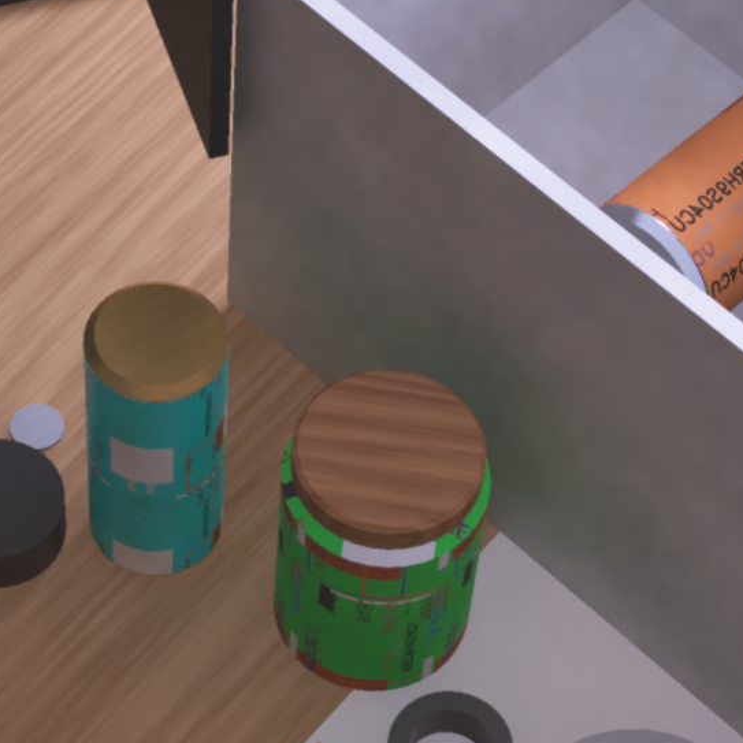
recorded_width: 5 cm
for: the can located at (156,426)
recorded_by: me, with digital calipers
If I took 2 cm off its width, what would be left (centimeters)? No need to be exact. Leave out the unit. 3
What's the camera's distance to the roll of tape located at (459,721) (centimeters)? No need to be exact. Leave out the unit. 116
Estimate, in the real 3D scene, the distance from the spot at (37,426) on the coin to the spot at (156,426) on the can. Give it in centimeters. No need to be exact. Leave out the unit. 14
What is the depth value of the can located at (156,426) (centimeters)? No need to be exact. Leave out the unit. 110
